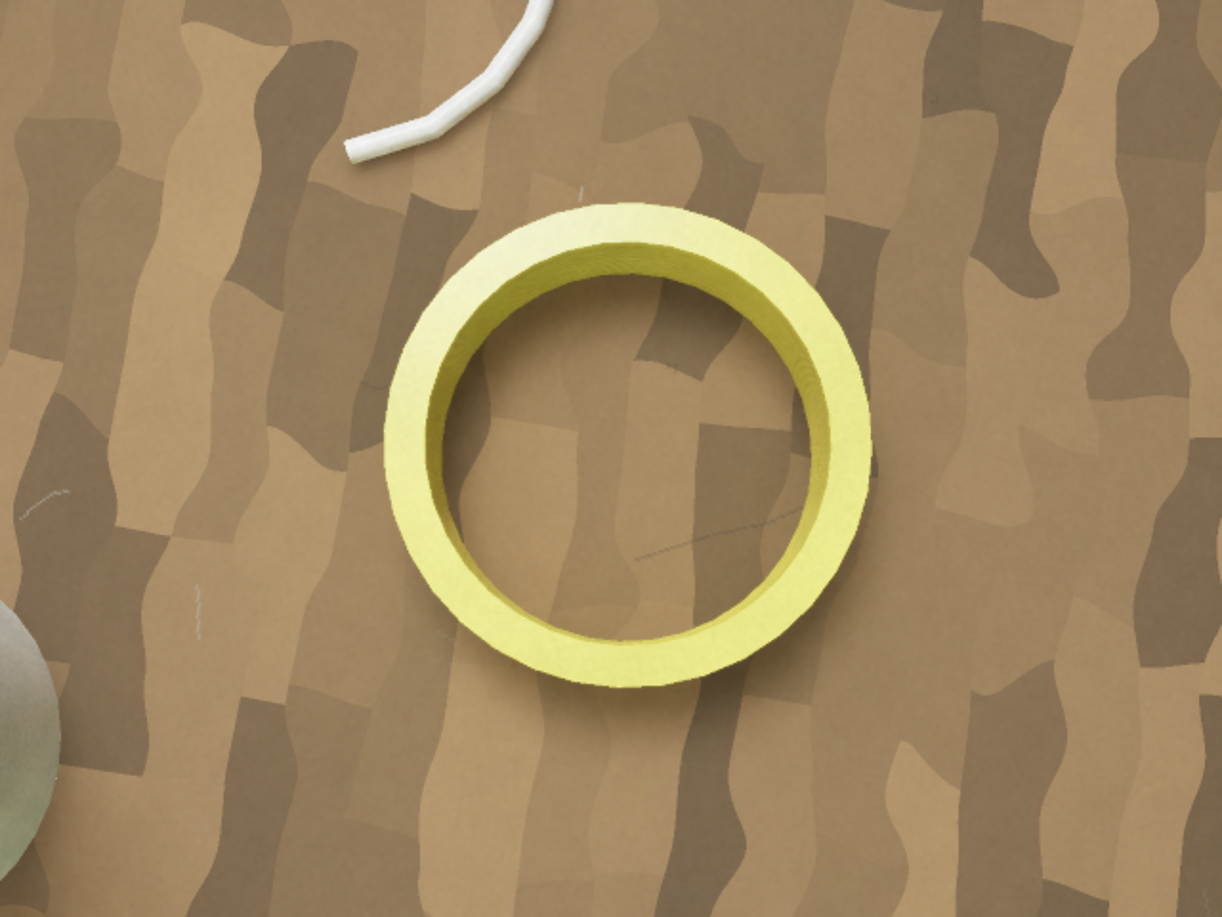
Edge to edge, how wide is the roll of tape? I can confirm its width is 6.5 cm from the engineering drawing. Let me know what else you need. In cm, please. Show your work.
Physical size ~ 6.5 cm (your figure)
No estimate is needed, so the answer is 6.5 cm.
